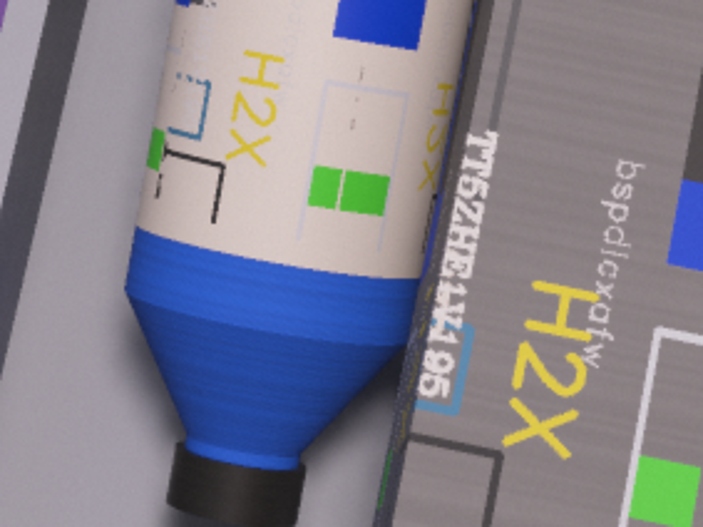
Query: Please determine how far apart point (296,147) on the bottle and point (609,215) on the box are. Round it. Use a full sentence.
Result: The straight-line distance between point (296,147) on the bottle and point (609,215) on the box is 7 centimetres.
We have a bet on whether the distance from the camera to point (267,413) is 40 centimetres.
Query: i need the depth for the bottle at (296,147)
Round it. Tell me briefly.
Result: The depth of the bottle at (296,147) is 75 centimetres.
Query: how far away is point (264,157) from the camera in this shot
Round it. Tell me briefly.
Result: Point (264,157) is at a depth of 75 centimetres.
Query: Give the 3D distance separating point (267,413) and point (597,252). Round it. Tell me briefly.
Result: The Euclidean distance from point (267,413) to point (597,252) measures 9 centimetres.
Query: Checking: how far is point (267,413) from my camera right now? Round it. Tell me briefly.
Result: Point (267,413) has a depth from the camera of 77 centimetres.
